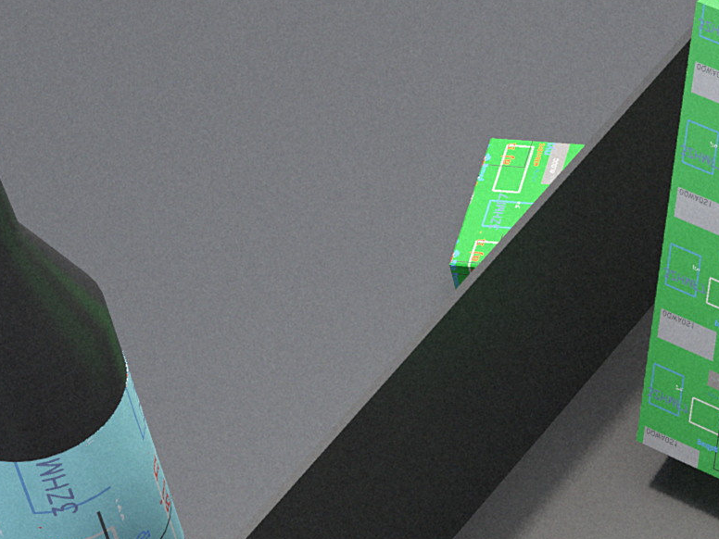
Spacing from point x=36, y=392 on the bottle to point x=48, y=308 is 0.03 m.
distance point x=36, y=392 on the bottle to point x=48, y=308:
0.03 m
